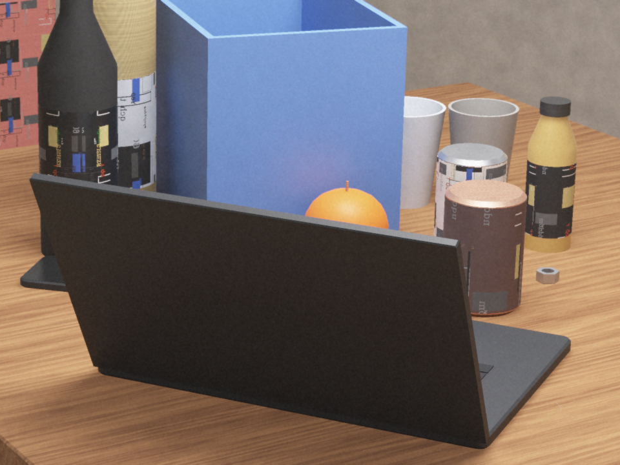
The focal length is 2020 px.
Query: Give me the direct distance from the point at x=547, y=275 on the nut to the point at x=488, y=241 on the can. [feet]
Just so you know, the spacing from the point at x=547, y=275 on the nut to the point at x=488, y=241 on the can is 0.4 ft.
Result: 0.4 ft
